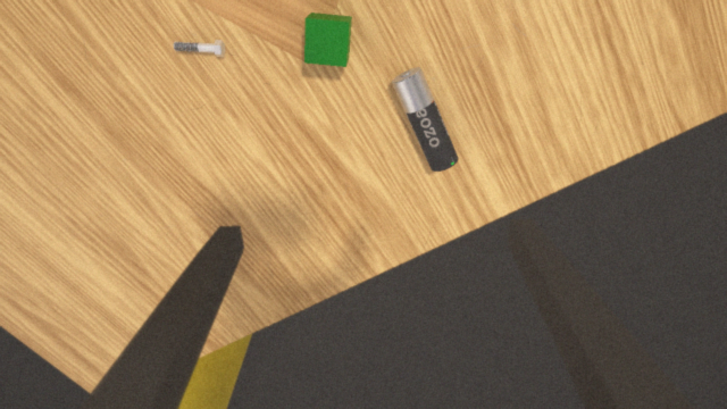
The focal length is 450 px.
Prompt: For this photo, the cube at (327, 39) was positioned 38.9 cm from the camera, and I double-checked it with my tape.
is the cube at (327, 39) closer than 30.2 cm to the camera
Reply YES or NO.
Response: NO

